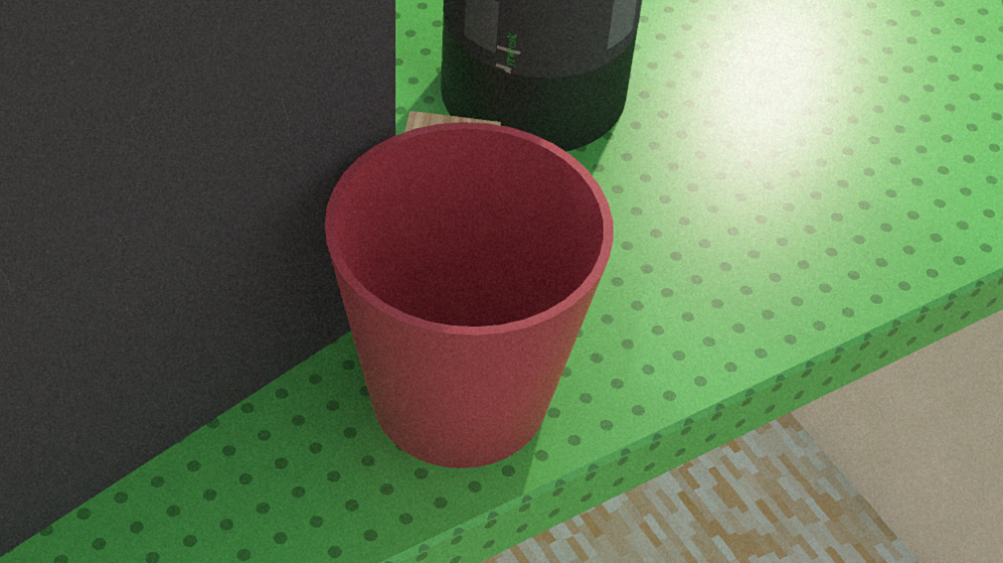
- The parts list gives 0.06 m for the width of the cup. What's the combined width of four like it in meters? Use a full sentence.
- It works out to 0.24 m.
